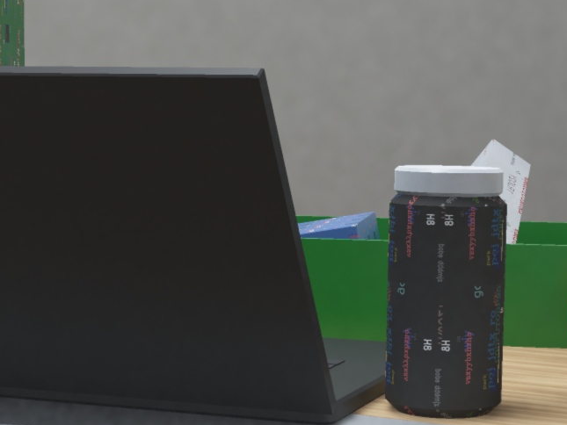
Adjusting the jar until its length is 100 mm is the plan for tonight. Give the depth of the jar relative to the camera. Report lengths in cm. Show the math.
Physical size ≈ 13.8 cm
Edges: (443, 418), (449, 166)
Size in the image = sqrt((449 - 443)^2 + (418 - 166)^2) = 252 px
Focal length ≈ 1480 px
Distance from the camera = focal length * physical size / size in the image = 1480 * 13.8 / 252 = 81.0 cm
